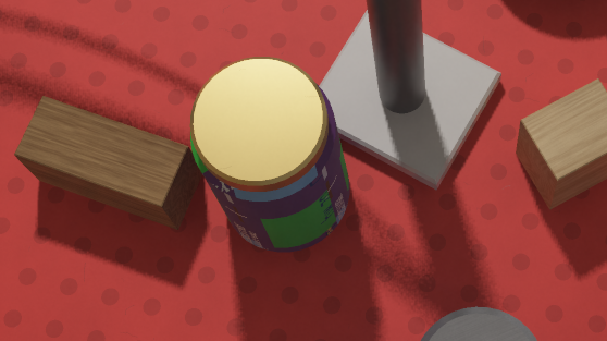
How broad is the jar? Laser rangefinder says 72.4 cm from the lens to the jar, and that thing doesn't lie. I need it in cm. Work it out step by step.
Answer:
Depth = 72.4 cm (given)
Edge pixels: (211, 189), (334, 118)
Size in the image = sqrt((334 - 211)**2 + (189 - 118)**2) = 142 px
Focal length ~ 1400 px
Physical size = depth * size in the image / focal length = 72.4 * 142 / 1400 = 7.3 cm
